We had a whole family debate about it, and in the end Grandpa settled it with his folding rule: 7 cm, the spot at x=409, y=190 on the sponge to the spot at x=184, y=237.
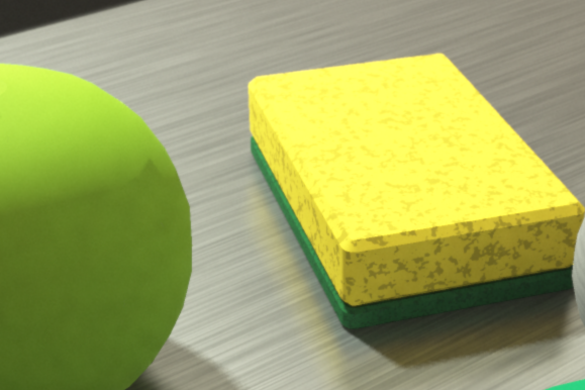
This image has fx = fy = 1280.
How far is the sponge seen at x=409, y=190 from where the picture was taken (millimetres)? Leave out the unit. 307
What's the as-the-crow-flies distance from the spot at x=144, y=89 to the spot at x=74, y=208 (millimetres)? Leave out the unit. 181
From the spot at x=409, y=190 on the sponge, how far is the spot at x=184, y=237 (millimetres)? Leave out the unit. 70
